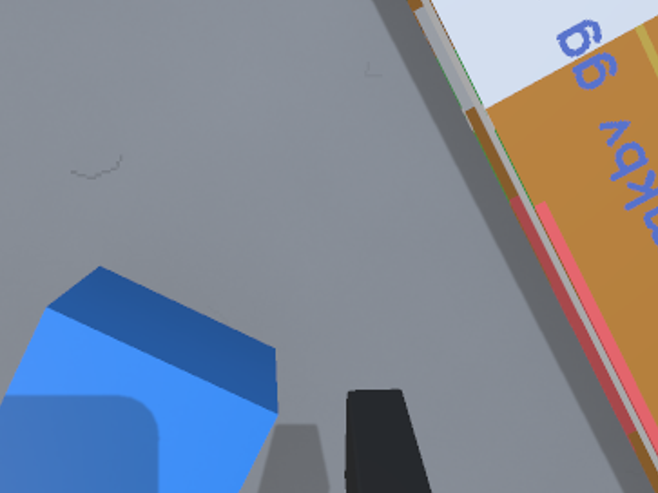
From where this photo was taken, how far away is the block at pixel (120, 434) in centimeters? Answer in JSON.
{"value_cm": 11}

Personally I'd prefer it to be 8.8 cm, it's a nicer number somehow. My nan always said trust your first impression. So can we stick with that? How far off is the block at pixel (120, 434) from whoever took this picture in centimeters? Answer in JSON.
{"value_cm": 11}

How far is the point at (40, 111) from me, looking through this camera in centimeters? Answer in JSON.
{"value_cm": 13.7}

